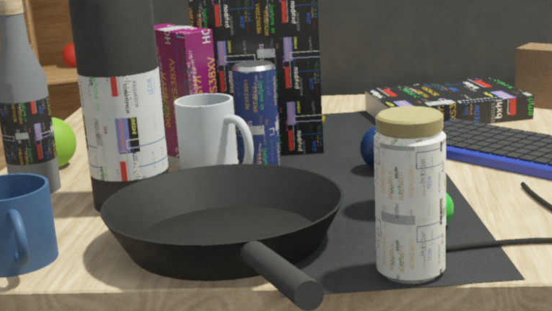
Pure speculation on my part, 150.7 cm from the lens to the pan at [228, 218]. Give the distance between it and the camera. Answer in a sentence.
Relative to the camera, the pan at [228, 218] sits at a depth of 95.6 cm.
